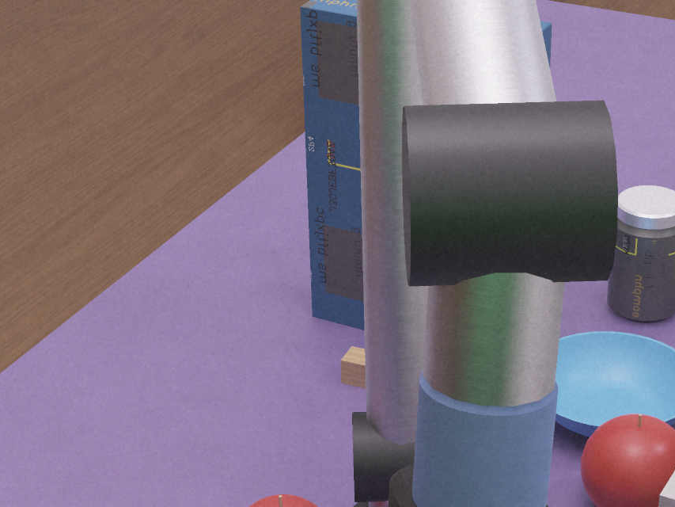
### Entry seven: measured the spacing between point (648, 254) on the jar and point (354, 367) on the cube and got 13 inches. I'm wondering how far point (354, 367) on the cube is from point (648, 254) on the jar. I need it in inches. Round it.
13 inches

